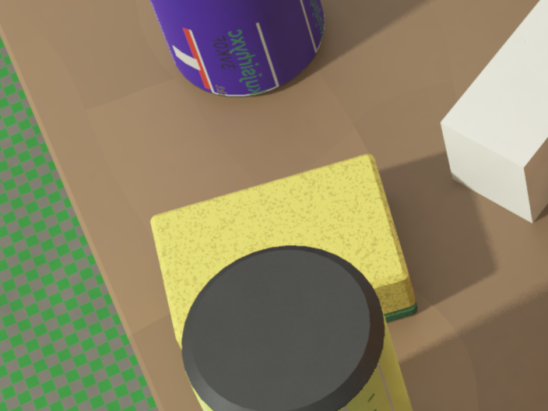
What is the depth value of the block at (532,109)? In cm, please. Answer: 79.5
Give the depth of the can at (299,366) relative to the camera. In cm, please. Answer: 66.5
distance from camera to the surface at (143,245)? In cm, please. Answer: 84.5
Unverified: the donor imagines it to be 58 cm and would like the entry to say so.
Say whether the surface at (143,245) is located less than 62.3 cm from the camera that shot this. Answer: no
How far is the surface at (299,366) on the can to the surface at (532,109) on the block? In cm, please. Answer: 18
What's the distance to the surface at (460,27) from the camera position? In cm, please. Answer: 87.1
